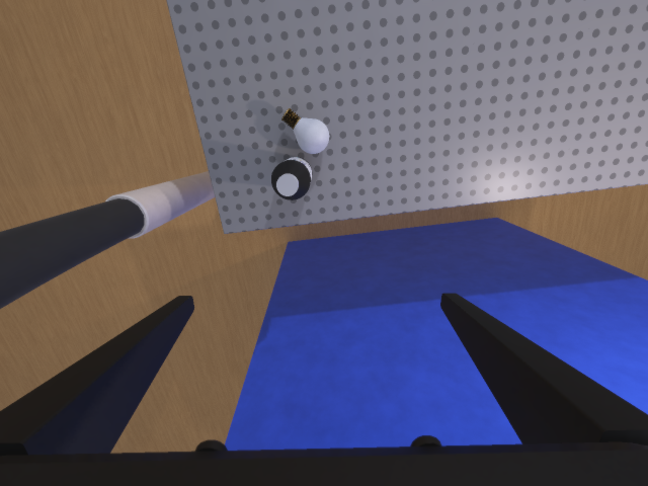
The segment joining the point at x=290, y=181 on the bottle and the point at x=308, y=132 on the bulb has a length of 5 inches.
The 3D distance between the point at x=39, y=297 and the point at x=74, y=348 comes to 15 inches.
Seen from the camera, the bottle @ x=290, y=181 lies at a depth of 15 inches.
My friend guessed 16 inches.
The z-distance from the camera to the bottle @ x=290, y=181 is 15 inches.
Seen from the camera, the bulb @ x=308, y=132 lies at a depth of 19 inches.
